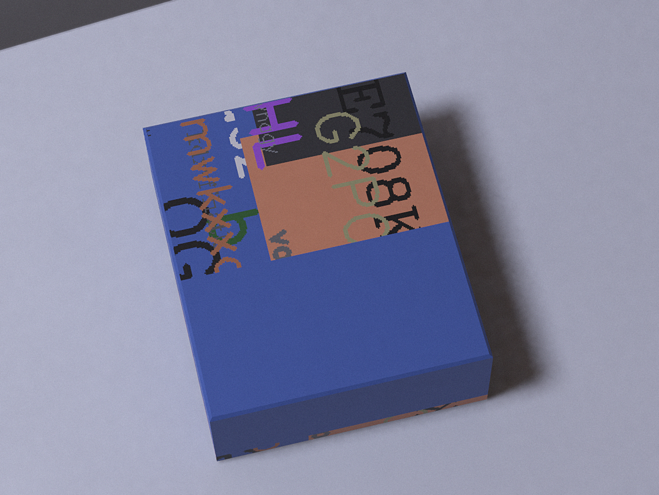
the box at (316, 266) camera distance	48.9 centimeters.
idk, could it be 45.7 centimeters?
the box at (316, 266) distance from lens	48.9 centimeters.
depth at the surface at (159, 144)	50.6 centimeters.
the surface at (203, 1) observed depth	56 centimeters.
